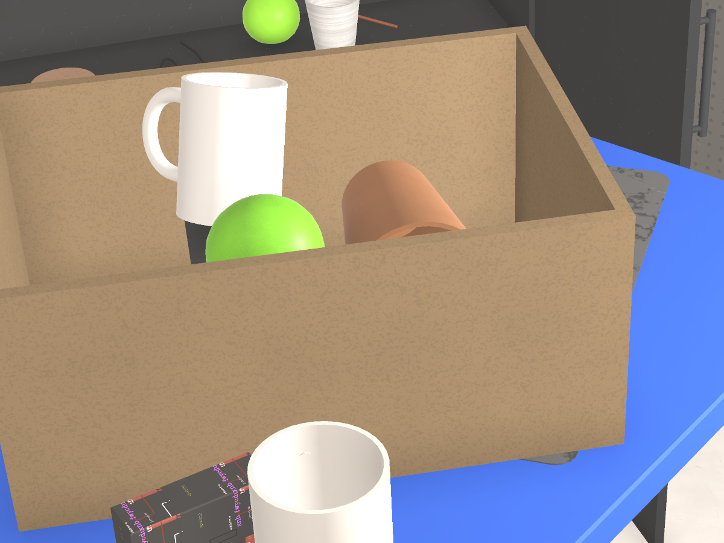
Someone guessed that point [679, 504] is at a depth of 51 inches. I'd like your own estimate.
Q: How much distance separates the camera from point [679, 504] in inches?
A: It's roughly 93.4 inches from the lens.
